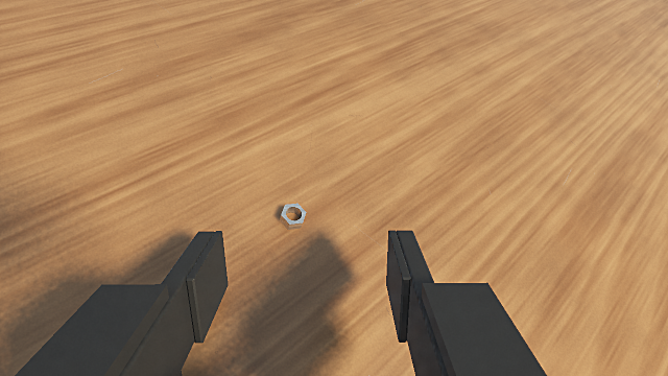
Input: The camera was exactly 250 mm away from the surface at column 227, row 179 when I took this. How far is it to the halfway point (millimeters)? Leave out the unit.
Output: 125
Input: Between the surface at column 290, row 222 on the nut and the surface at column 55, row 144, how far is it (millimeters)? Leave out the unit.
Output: 142
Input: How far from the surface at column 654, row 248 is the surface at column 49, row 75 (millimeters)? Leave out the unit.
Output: 444
